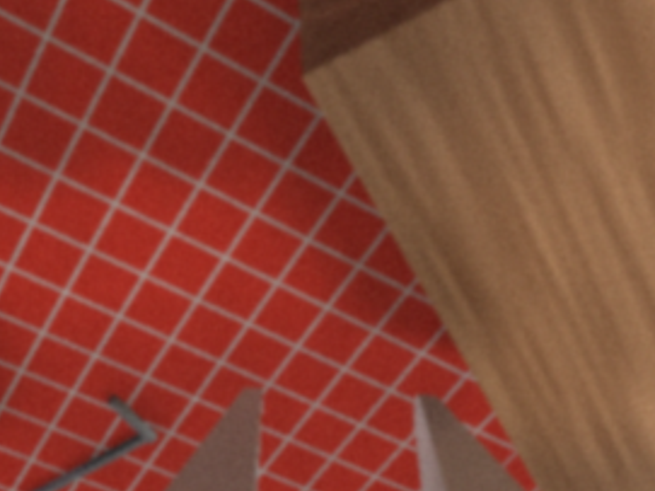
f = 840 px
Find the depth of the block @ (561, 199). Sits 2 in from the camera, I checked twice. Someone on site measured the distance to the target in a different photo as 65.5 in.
Using the given value, 2 in.
